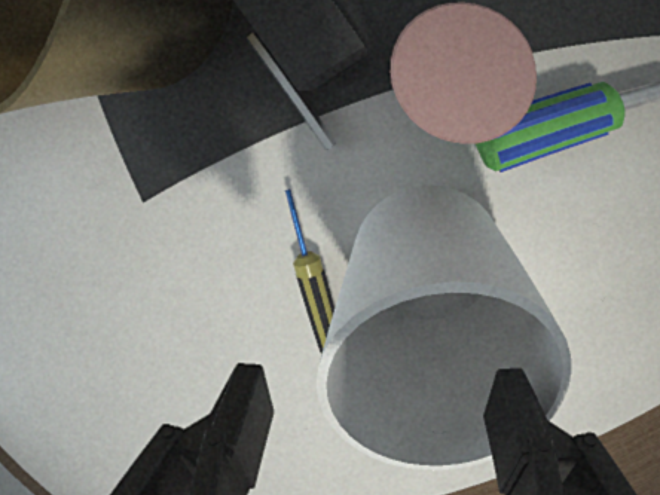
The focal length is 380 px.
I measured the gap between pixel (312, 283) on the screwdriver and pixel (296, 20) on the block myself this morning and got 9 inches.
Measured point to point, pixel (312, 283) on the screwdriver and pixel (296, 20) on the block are 9 inches apart.
